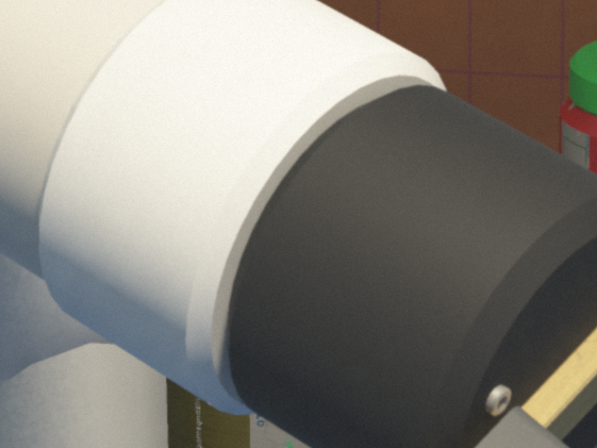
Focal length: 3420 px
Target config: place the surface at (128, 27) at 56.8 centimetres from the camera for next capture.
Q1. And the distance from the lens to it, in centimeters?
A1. 59.2 cm

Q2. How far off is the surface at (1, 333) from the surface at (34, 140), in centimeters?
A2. 20.7 cm

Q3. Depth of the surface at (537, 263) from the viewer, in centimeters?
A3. 55.1 cm

